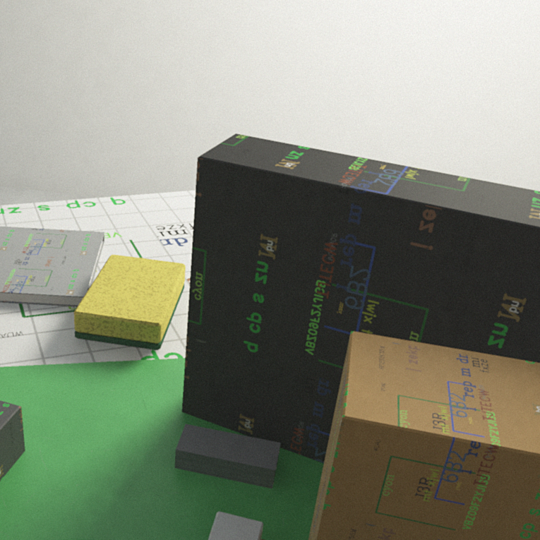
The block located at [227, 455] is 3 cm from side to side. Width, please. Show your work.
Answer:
Actual size ≈ 3.0 cm, as given
No estimate is needed, so the answer is 3.0 cm.
